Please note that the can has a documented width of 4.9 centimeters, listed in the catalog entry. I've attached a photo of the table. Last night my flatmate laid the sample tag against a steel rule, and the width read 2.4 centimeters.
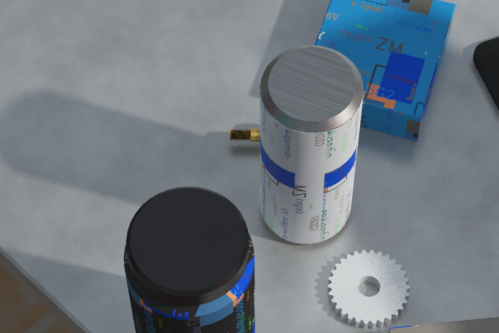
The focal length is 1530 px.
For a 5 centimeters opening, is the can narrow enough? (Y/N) Y.
